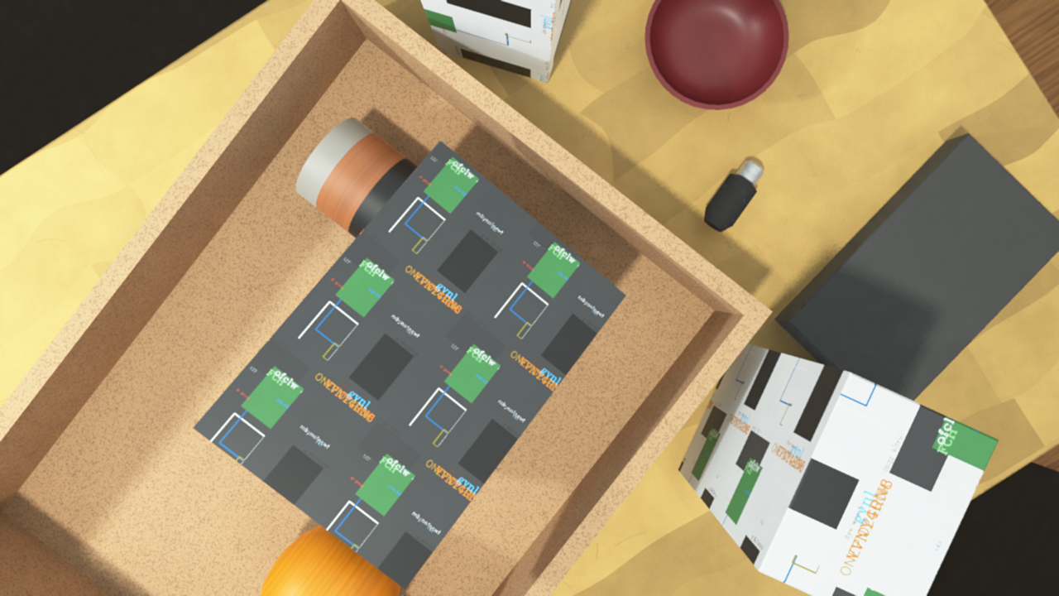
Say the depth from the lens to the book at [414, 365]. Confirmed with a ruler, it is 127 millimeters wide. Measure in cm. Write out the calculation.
Real size = 12.7 cm (your figure)
Edges: (316, 284), (518, 437)
Size in pixels = sqrt((518 - 316)**2 + (437 - 284)**2) = 253 px
Focal length ~ 820 px
Distance = focal length * real size / size in pixels = 820 * 12.7 / 253 = 41.2 cm
